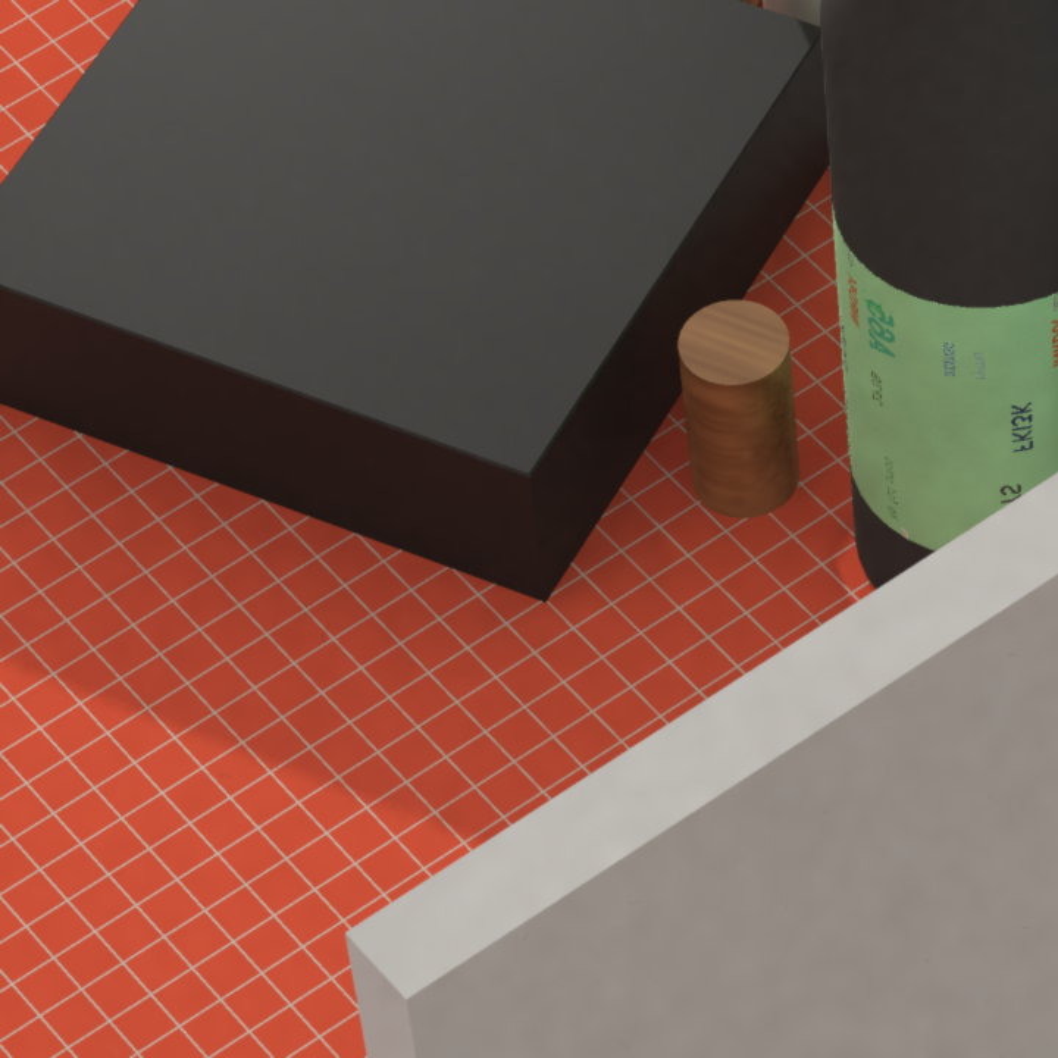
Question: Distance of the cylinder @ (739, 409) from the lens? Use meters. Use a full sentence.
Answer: Measured from the camera, the cylinder @ (739, 409) is 1.95 m away.

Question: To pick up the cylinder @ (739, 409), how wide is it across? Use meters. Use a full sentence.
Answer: The true width of the cylinder @ (739, 409) is 0.03 m.

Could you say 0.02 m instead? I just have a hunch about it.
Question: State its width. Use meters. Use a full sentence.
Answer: The width across the cylinder @ (739, 409) works out to 0.03 m.

